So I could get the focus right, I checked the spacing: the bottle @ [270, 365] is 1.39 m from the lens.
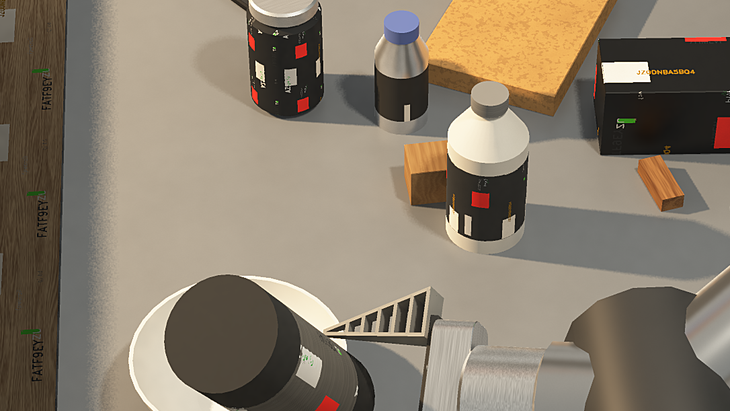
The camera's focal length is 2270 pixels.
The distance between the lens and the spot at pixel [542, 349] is 1.47 m.
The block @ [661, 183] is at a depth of 1.91 m.
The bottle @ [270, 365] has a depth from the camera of 1.39 m.
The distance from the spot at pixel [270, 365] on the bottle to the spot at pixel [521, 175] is 0.49 m.
